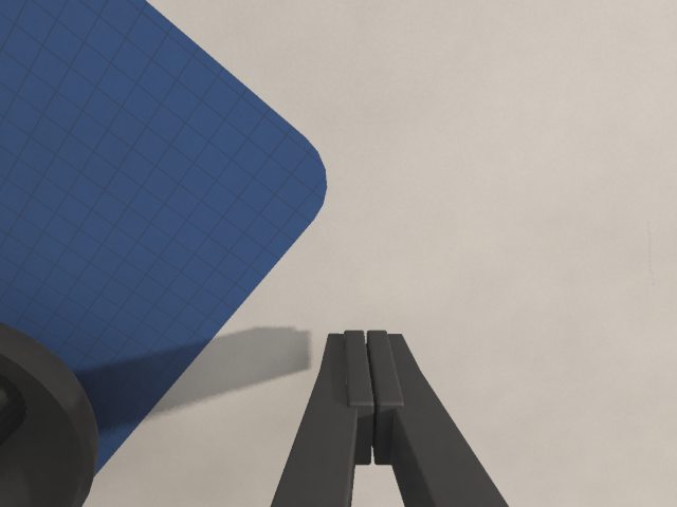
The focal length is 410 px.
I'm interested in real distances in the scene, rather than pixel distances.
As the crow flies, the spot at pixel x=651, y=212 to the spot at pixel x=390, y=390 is 0.101 metres.
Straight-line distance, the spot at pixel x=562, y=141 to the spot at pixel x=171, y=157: 0.115 metres.
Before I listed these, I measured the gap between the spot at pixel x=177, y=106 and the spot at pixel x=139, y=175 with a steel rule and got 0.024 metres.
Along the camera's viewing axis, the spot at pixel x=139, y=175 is 0.121 metres out.
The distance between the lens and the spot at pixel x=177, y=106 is 0.115 metres.
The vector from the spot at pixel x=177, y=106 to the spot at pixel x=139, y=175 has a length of 0.024 metres.
